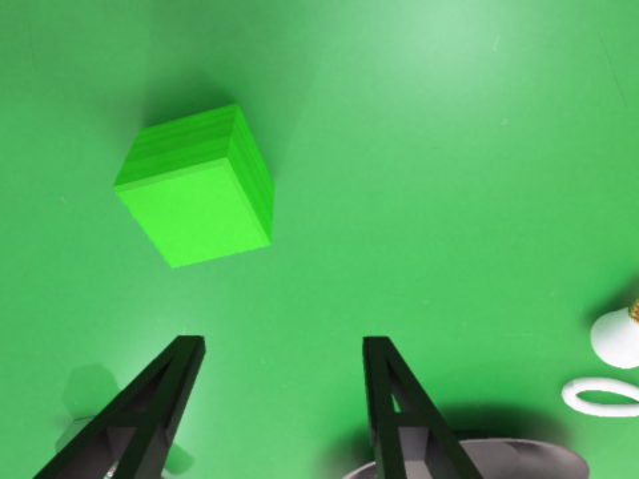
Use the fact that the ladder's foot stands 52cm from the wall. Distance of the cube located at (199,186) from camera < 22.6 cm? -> Yes.
